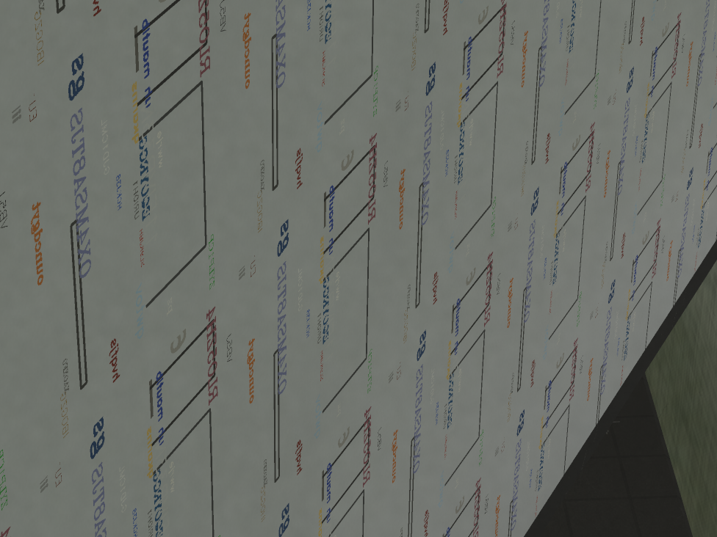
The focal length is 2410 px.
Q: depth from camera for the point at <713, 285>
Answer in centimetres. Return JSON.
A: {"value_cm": 100.4}
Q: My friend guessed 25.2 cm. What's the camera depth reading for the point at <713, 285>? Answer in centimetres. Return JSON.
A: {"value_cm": 100.4}
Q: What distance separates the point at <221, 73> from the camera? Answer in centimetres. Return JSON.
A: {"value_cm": 40}
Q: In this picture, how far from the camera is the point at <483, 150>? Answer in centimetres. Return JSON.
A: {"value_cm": 53.5}
